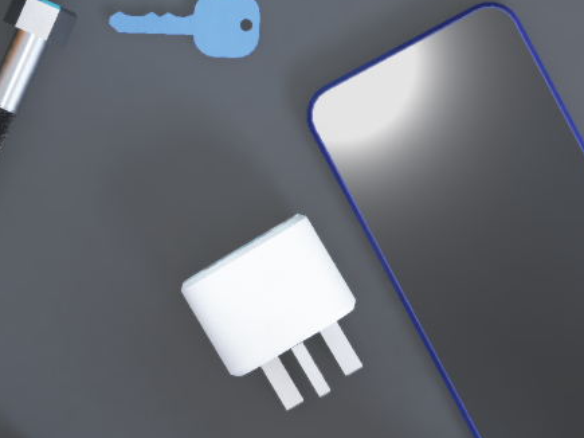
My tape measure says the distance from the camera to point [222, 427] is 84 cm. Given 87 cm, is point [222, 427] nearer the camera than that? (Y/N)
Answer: Y
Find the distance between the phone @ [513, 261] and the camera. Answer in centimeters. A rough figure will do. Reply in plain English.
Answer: It's 83 cm away.
